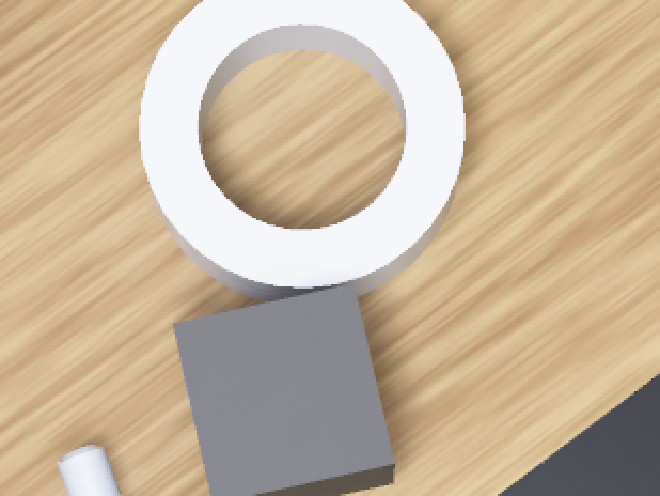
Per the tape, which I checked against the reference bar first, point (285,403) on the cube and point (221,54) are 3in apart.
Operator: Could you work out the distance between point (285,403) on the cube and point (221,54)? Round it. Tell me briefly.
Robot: 3in
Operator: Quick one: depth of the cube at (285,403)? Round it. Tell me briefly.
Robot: Depth: 34in.
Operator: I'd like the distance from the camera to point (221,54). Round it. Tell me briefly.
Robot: 35in.
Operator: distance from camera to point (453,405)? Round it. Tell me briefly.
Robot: Depth: 36in.
